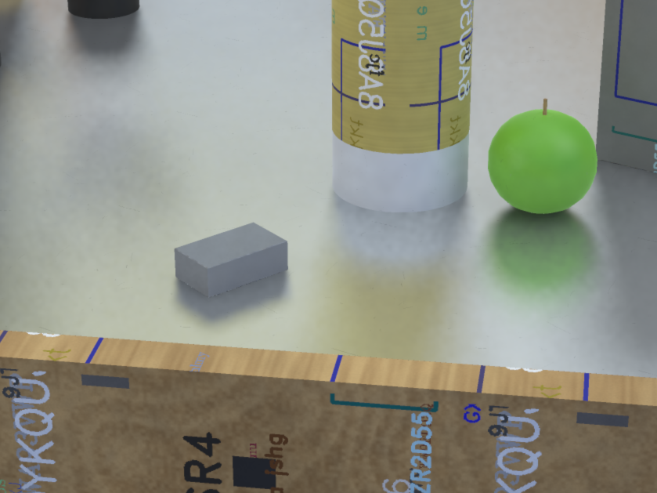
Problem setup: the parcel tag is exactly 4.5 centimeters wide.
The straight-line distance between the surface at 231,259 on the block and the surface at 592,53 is 47.6 centimeters.
